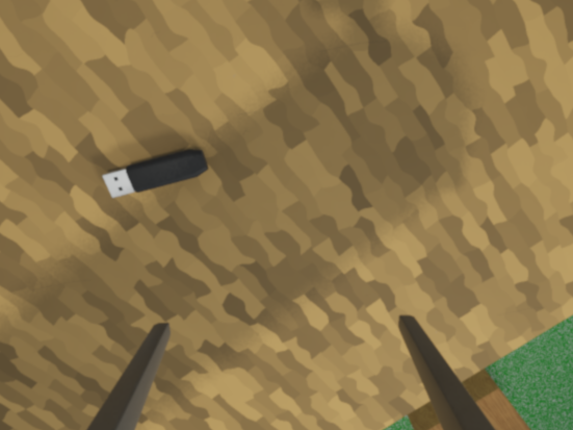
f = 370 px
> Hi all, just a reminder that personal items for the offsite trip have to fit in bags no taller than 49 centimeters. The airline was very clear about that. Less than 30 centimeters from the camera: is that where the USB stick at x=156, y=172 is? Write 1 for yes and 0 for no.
1
